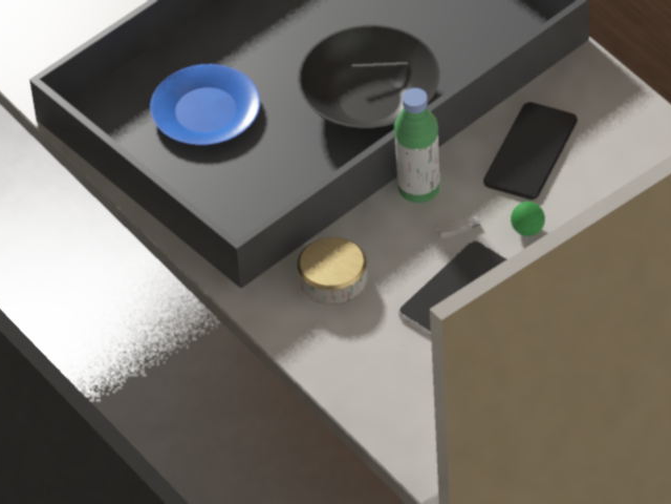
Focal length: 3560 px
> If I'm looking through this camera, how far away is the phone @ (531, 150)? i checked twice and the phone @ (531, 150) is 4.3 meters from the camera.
4.3 meters.
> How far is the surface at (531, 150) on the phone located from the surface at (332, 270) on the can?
Roughly 0.31 meters.
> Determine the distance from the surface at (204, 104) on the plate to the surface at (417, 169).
Roughly 0.32 meters.
